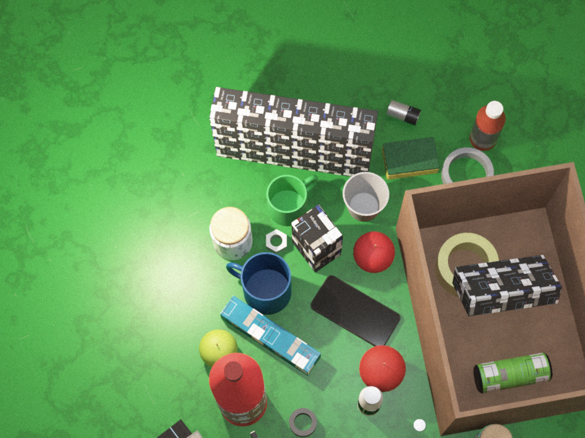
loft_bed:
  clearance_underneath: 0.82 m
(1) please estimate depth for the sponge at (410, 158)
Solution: 2.2 m.
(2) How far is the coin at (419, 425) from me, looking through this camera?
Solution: 2.1 m.
